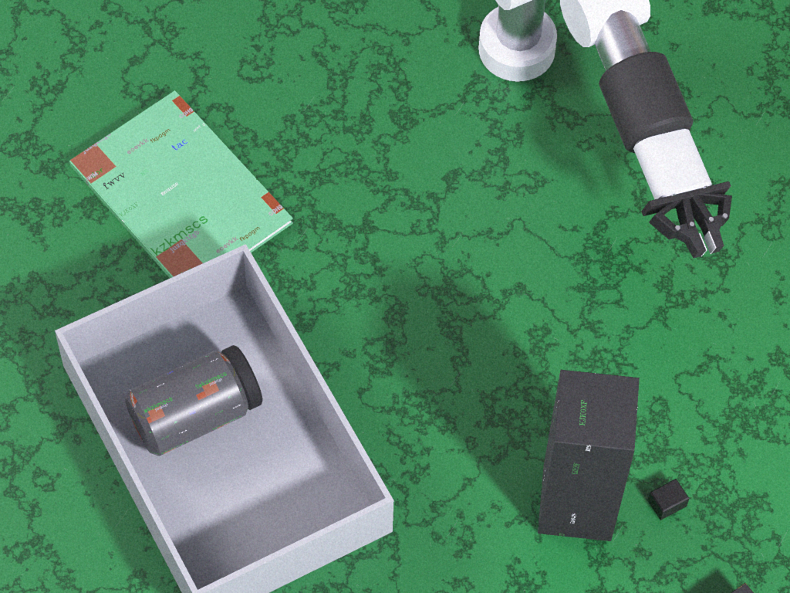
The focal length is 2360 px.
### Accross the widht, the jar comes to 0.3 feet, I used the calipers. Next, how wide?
0.3 feet

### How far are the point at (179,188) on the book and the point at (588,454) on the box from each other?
2.5 feet

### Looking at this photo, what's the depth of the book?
10.6 feet

